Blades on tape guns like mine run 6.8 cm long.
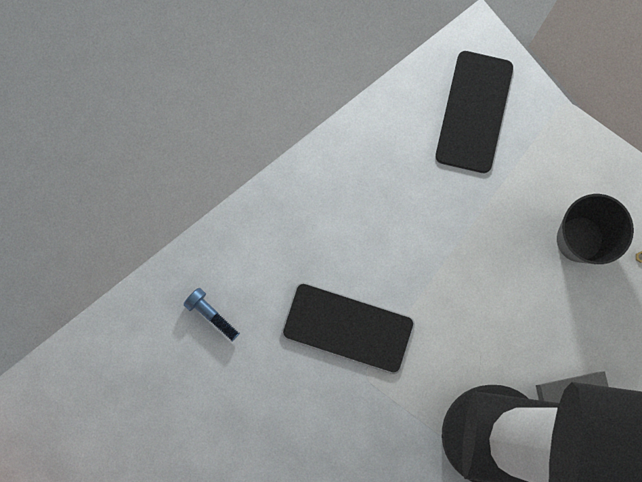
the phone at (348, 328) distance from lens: 142.3 cm
